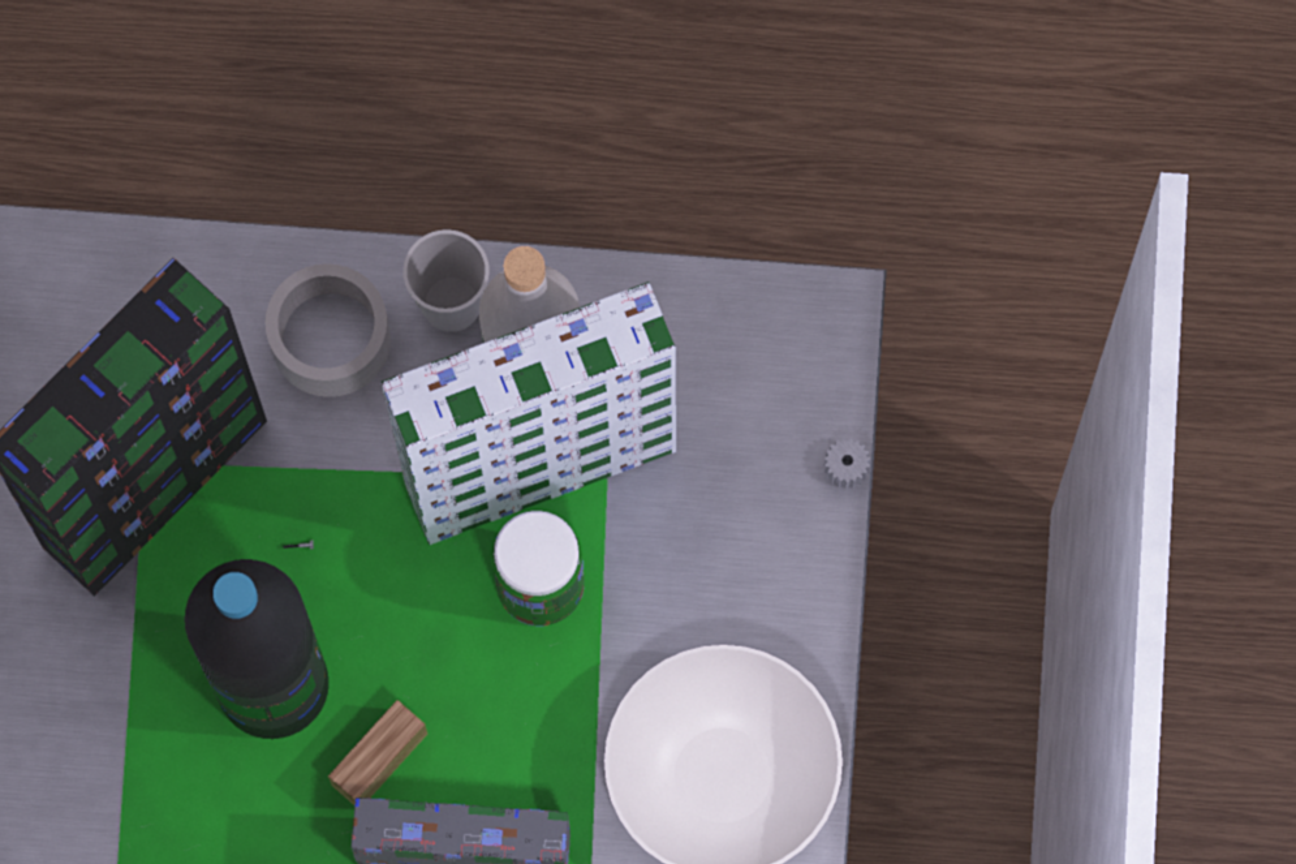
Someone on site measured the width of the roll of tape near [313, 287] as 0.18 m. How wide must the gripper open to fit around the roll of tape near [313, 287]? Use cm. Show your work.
Actual size = 18.0 cm (your figure)
Answer: 18.0 cm
